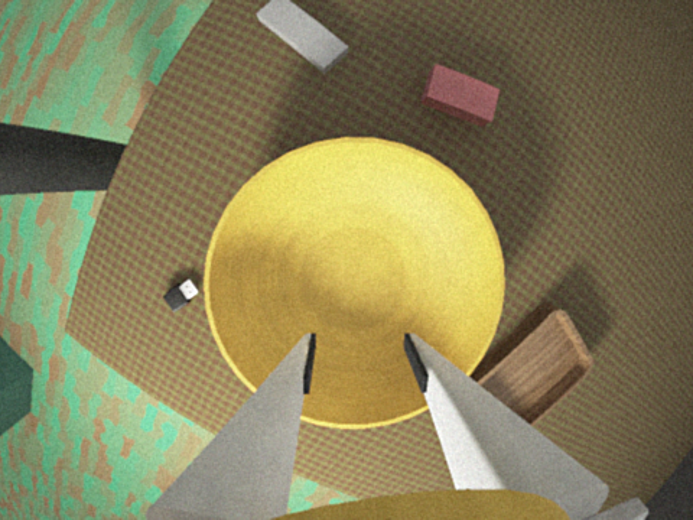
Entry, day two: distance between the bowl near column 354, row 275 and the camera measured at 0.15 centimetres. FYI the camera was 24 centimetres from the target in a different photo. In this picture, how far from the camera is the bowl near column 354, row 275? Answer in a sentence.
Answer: About 25.8 centimetres, going by the photo. Is 0.15 centimetres a typo?
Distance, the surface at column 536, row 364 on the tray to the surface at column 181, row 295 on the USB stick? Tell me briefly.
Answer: Somewhere around 31.1 centimetres.
